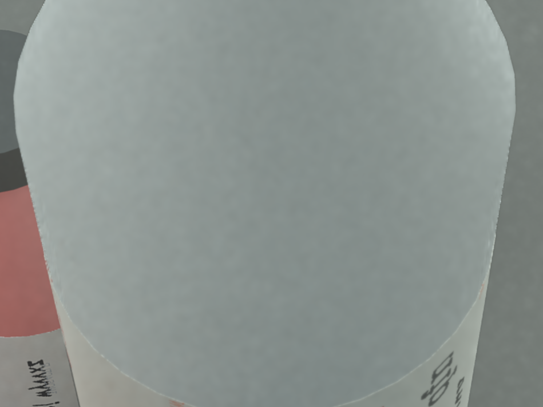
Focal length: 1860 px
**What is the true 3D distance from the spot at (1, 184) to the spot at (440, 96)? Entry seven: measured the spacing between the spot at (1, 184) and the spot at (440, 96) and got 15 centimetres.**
15 centimetres

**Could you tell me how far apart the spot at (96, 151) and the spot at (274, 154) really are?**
Around 3.1 centimetres

